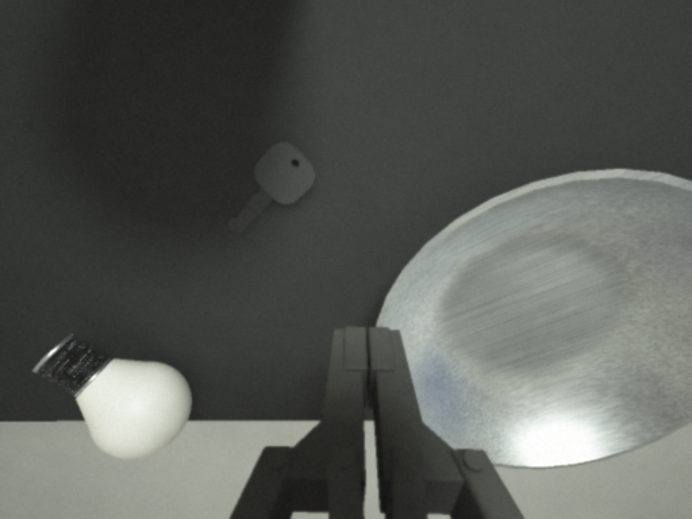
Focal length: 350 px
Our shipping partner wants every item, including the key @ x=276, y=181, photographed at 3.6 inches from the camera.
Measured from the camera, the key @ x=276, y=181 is 6.5 inches away.
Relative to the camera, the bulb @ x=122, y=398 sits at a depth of 7.4 inches.
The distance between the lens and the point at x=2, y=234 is 7.6 inches.
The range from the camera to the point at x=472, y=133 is 6 inches.
